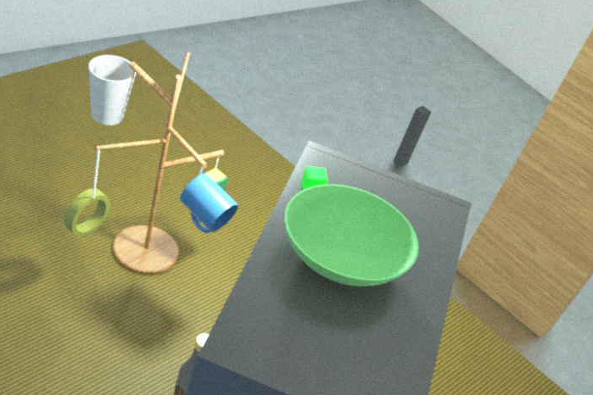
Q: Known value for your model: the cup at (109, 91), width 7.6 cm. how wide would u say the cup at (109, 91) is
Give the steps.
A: Real size = 7.6 cm (from the question)
There's nothing to calculate: the width is 7.6 cm.
